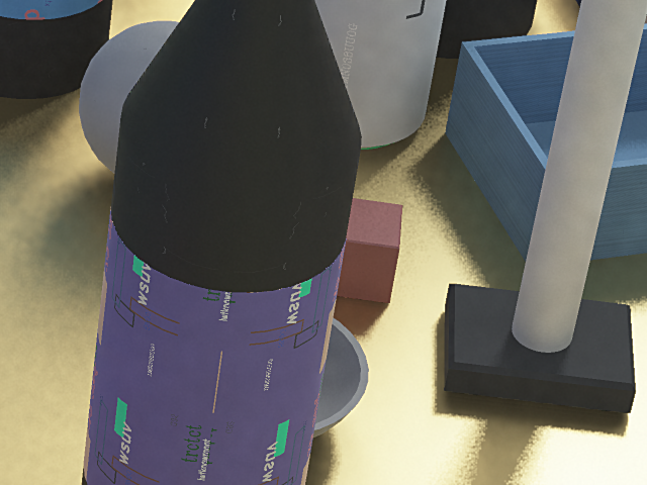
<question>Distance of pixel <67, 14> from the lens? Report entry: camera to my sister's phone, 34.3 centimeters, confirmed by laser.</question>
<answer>126.1 centimeters.</answer>
